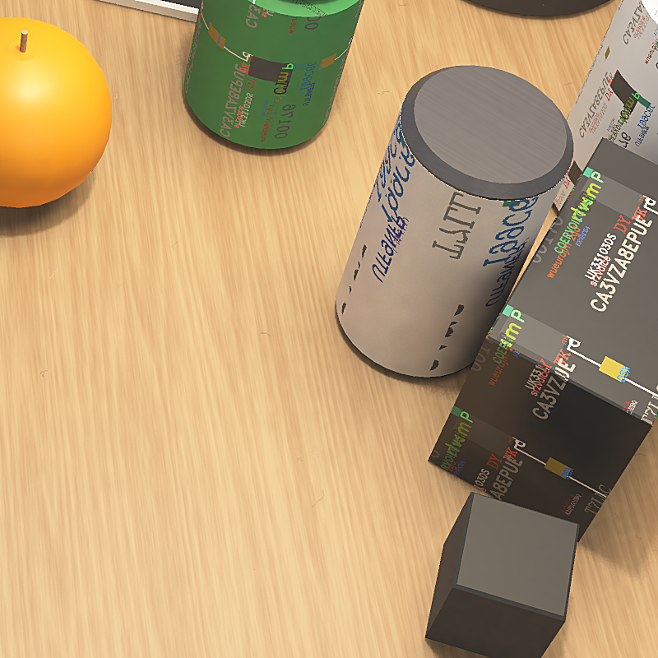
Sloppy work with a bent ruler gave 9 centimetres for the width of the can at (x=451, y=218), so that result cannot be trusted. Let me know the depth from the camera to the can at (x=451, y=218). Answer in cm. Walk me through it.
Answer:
Real span ≈ 6.4 cm
Edge pixels: (374, 185), (526, 258)
Span in pixels = sqrt((526 - 374)^2 + (258 - 185)^2) = 169 px
Focal length ≈ 1830 px
Depth = focal length * real span / span in pixels = 1830 * 6.4 / 169 = 69.3 cm
